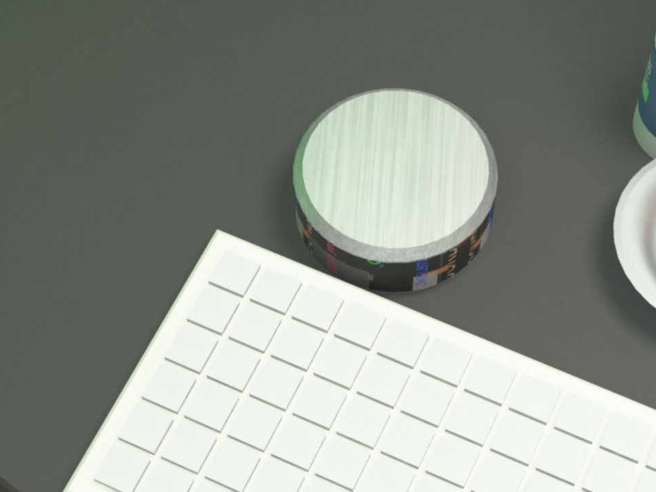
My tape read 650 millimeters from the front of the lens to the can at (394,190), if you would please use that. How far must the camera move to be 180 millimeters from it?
Going by the figure you gave, it's 470 millimeters.
